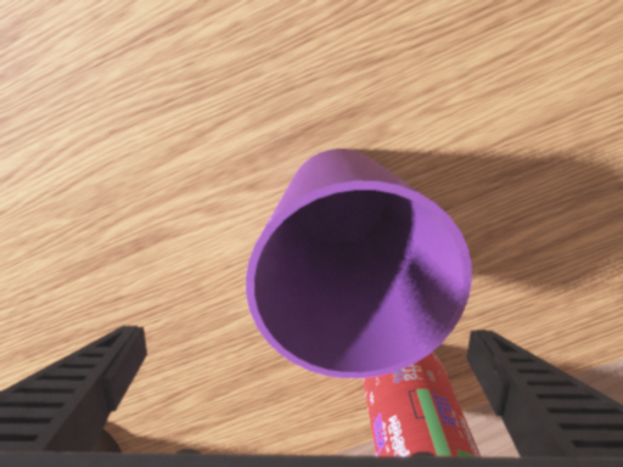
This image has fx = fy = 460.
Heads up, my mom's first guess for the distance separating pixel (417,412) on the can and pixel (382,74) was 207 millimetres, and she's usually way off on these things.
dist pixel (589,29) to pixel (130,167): 243 millimetres
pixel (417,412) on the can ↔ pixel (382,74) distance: 174 millimetres
